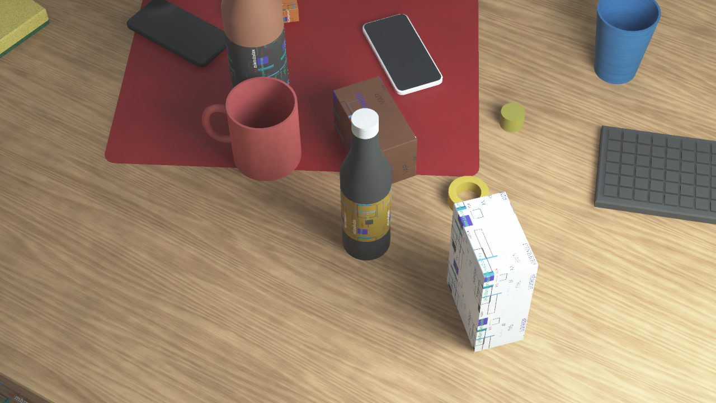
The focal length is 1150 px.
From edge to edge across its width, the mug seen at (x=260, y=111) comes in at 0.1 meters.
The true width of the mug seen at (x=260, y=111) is 0.1 meters.
